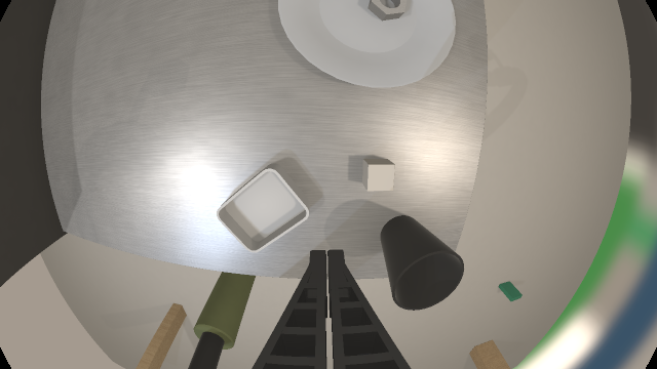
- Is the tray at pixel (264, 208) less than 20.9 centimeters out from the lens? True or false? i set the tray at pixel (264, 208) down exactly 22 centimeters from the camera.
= false
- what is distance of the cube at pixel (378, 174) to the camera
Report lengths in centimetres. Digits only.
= 19.1
